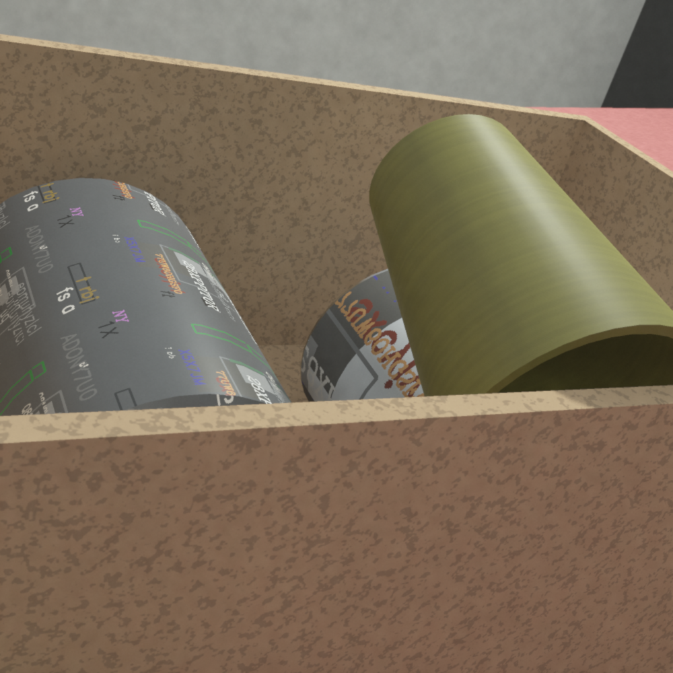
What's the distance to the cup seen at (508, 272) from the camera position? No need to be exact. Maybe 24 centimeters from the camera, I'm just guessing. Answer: About 22 centimeters
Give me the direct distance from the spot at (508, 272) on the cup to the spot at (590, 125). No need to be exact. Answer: About 21 centimeters
